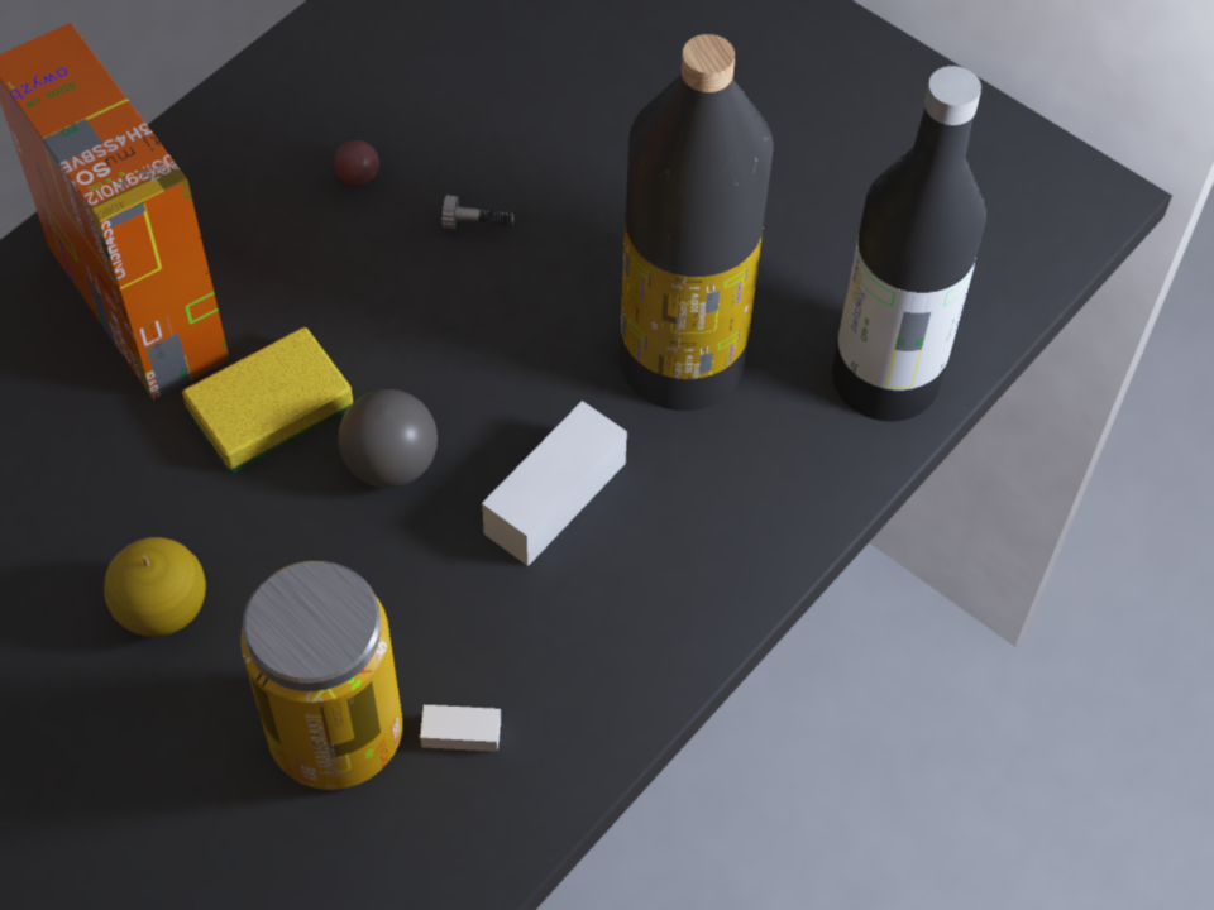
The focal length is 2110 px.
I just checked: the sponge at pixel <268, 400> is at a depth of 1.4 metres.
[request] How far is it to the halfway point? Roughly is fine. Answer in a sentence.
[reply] Going by the figure you gave, it's 0.7 metres.
